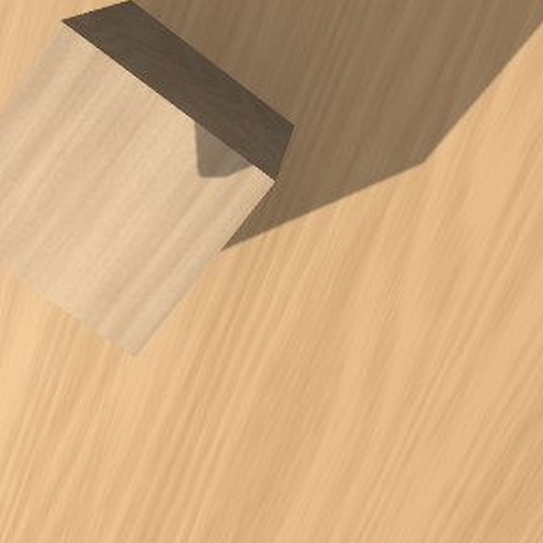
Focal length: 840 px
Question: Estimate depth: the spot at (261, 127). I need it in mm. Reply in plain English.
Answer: Depth: 143 millimetres.

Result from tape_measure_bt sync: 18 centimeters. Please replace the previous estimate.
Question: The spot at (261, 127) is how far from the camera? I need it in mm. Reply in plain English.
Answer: The camera is 180 millimetres from the spot at (261, 127).

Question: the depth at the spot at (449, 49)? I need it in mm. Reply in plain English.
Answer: 190 millimetres.

